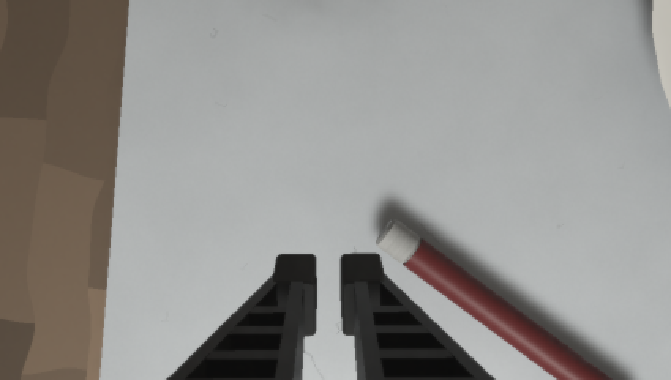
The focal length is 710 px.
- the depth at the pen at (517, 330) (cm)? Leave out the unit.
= 23
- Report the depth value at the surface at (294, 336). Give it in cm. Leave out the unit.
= 10.9
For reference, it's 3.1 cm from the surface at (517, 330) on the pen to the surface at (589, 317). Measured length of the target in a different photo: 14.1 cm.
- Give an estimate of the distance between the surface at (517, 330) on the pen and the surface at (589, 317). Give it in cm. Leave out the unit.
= 3.1
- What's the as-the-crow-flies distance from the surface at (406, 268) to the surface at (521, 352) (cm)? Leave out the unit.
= 4.9
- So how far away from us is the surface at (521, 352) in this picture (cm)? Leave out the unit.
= 25.3
